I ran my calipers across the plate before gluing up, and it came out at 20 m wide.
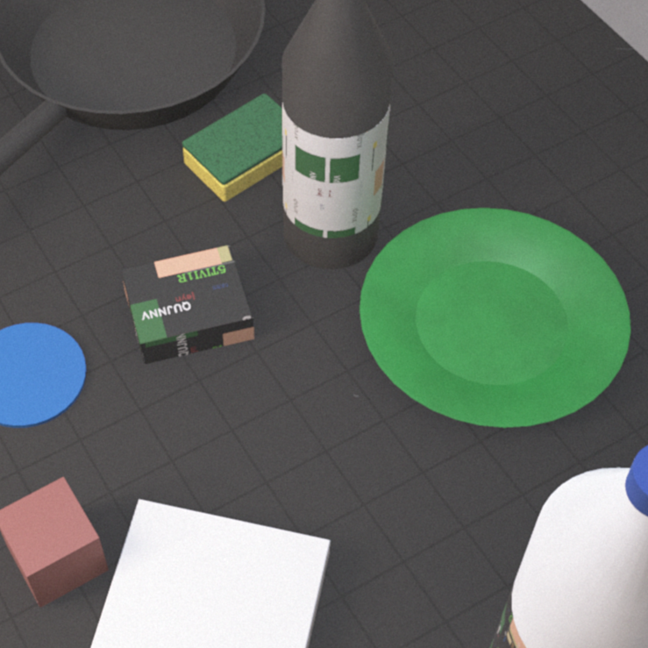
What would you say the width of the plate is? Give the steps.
20 m can't be right, so I'll go by the picture.
Distance from the camera ≈ 94.3 cm
Edge pixels: (360, 306), (630, 328)
Apparent span = √((630 - 360)² + (328 - 306)²) = 271 px
Focal length ≈ 1260 px
Actual span = distance from the camera × apparent span / focal length = 94.3 × 271 / 1260 = 20.3 cm
